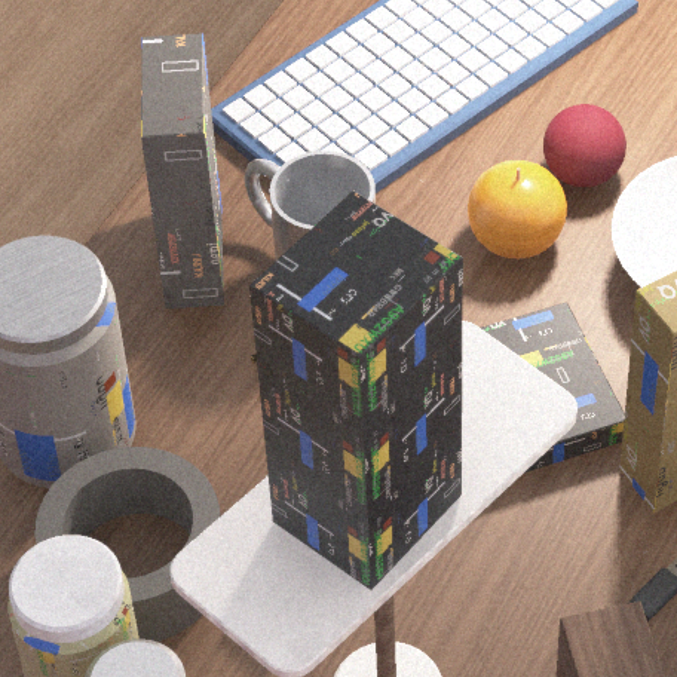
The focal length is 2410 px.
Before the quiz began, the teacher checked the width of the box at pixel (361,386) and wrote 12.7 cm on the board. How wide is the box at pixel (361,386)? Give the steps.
Real size = 12.7 cm, as given
So the width is 12.7 cm.
